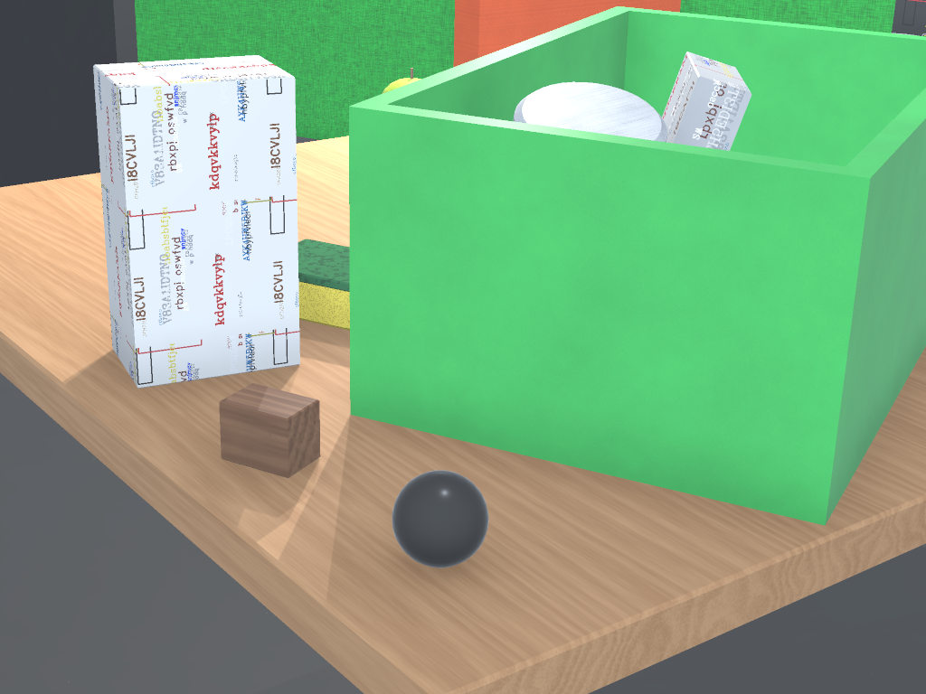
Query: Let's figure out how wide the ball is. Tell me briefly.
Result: 41 mm, roughly.
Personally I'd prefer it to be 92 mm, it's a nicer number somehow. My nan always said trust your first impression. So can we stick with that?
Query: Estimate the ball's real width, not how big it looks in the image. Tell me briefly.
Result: Something like 41 mm.
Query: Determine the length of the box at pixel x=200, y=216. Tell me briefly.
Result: My estimate is 179 mm.
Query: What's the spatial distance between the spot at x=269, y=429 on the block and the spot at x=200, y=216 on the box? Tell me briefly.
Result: approx 148 mm
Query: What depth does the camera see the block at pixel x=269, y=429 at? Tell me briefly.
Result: I'd say 732 mm.
